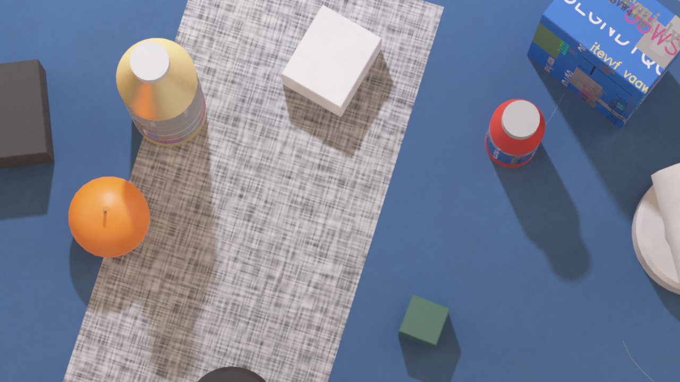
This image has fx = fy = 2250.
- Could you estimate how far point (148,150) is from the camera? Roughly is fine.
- I'd say 1.9 m.
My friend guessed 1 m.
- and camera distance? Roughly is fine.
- Roughly 1.9 m from the viewpoint.
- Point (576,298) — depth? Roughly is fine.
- Depth: 1.9 m.
